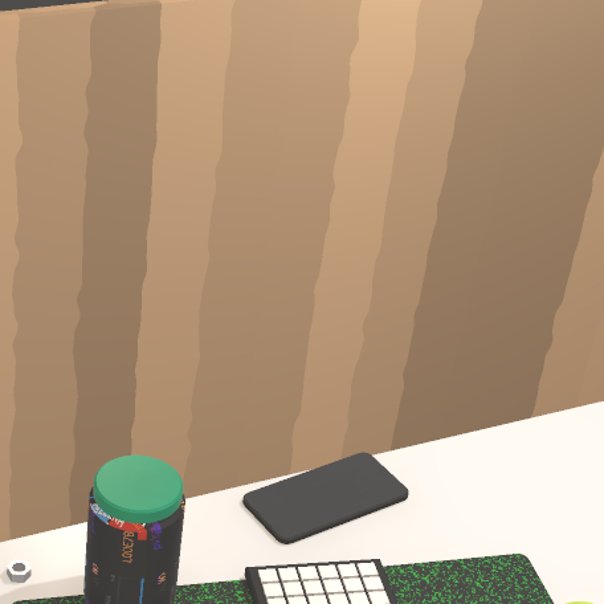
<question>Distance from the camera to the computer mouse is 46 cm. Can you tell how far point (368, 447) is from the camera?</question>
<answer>I'd estimate 198 cm.</answer>
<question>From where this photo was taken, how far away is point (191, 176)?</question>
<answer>It's 161 cm away.</answer>
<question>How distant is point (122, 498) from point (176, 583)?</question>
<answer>It's about 12 cm.</answer>
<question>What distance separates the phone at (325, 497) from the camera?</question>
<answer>The camera is 153 cm from the phone at (325, 497).</answer>
